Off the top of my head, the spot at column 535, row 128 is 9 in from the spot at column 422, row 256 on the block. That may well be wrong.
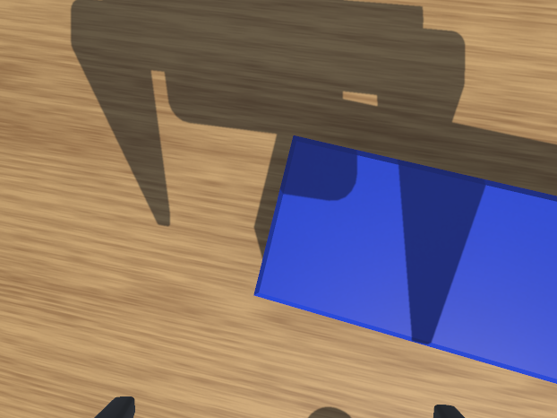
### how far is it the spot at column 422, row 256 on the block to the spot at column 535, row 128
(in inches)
2.1 in

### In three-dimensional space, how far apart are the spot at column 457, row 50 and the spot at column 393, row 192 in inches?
2 in

